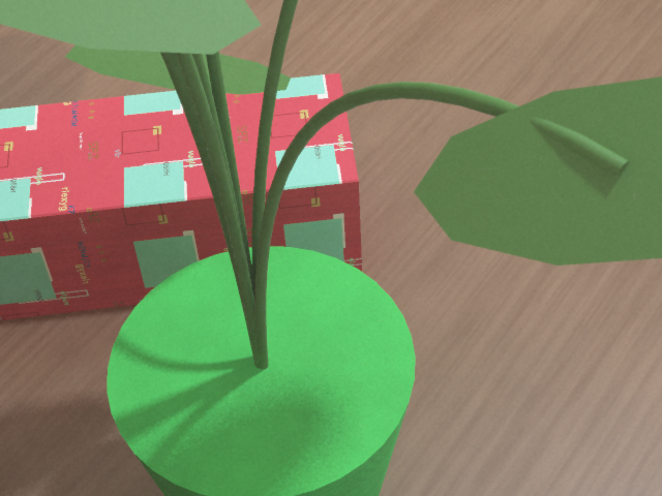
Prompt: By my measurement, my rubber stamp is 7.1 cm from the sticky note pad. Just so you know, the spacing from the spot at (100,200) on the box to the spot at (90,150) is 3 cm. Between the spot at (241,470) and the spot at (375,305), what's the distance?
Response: 8 cm

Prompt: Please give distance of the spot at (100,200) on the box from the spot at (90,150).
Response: 3 cm

